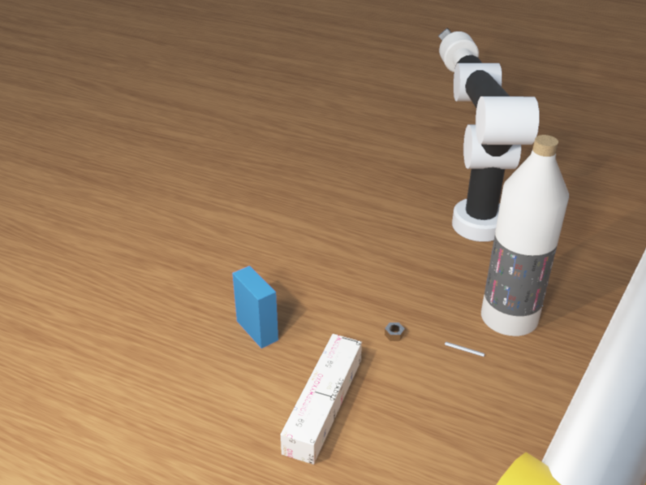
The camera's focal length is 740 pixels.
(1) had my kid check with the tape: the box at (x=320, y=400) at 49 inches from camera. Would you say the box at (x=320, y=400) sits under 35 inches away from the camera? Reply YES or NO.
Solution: NO
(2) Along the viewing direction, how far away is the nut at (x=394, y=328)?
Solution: 57 inches
